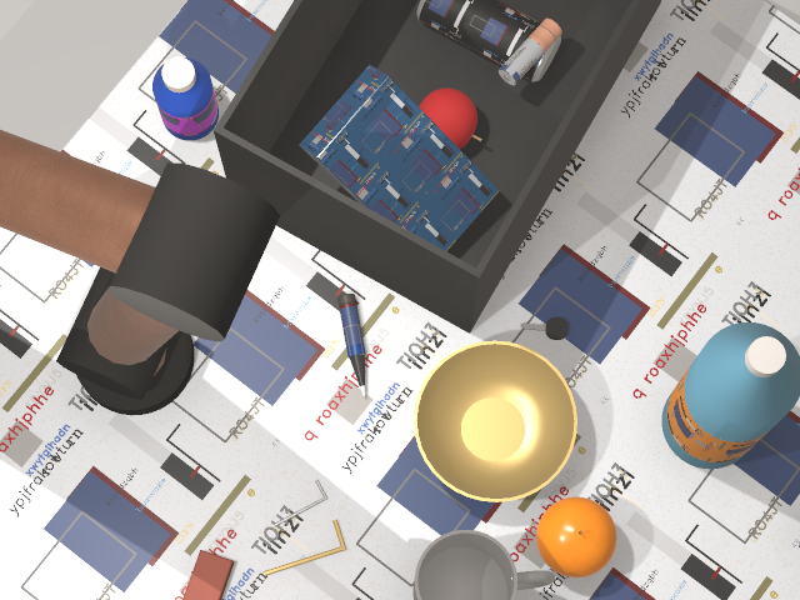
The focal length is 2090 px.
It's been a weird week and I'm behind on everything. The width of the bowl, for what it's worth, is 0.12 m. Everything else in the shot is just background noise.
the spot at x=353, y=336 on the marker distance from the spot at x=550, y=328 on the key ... 0.15 m
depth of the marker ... 1.6 m
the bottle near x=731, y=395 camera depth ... 1.39 m
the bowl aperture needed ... 0.12 m
